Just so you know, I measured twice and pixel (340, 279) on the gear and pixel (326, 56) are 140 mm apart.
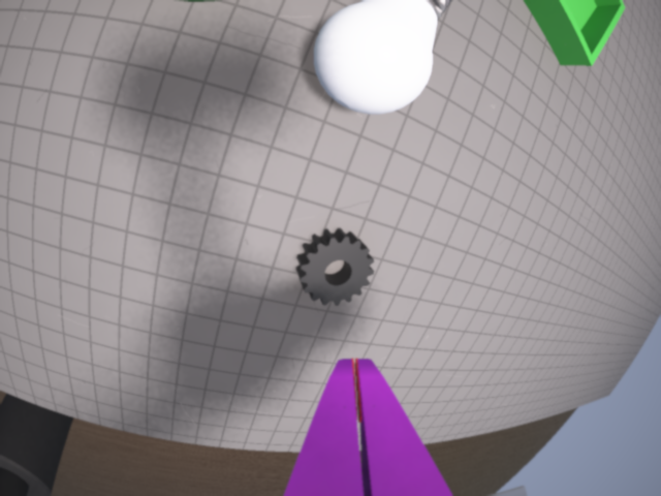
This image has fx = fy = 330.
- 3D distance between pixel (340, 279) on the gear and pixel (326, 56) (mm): 140
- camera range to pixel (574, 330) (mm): 381
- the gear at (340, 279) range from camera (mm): 219
